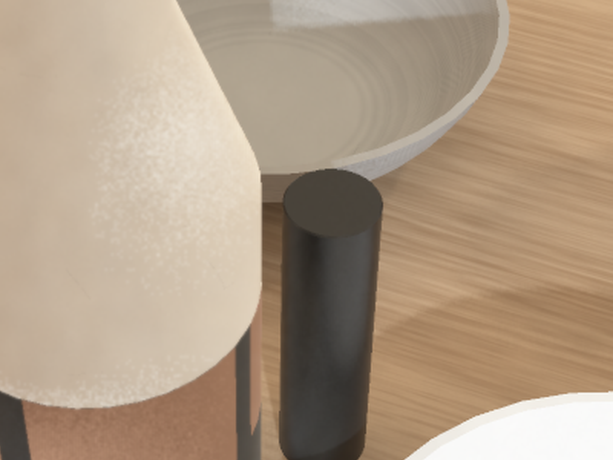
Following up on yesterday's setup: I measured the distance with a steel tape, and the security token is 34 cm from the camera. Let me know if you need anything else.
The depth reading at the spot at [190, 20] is 53 cm.
